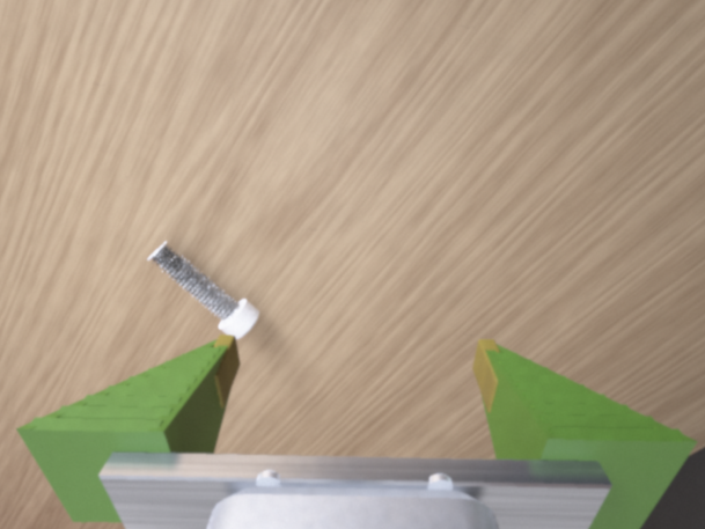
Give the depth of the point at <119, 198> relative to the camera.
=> I'd say 11 in.
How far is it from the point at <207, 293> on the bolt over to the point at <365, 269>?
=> About 5 in apart.
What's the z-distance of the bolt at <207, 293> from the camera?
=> The depth is 12 in.
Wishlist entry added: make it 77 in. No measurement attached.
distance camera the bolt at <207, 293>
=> 12 in from the camera.
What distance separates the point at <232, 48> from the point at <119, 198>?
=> I'd say 5 in.
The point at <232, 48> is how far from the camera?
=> The depth is 10 in.
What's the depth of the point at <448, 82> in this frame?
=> Close to 10 in.
